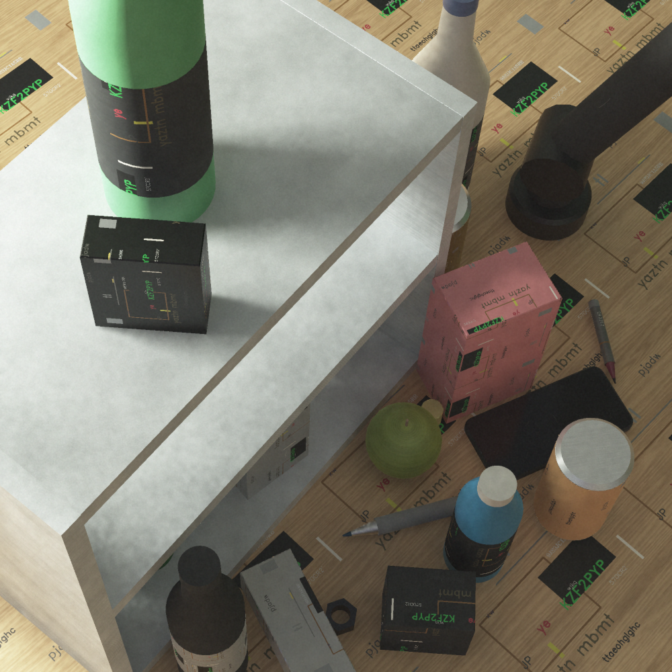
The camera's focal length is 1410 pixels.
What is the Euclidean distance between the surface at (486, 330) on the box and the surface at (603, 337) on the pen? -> Roughly 22 centimetres.
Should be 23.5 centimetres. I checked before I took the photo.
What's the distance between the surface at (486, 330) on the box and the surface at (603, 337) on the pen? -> 23.5 centimetres.
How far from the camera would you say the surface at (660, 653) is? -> Roughly 129 centimetres.
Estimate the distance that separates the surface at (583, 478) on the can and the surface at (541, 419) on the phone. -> Roughly 16.8 centimetres.
